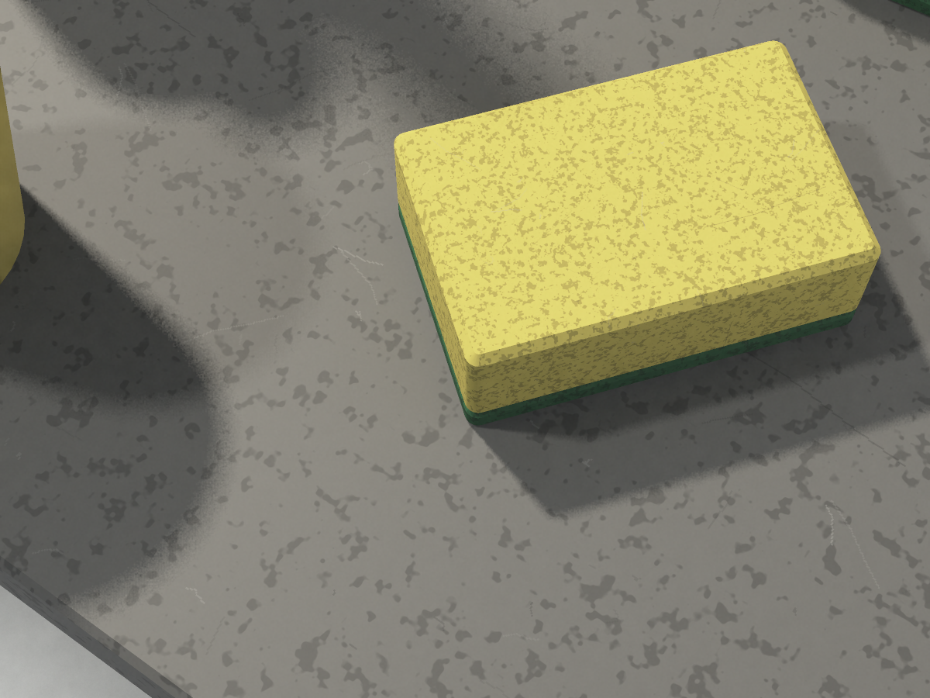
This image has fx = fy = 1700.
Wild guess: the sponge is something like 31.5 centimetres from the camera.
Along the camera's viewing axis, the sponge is 38 centimetres out.
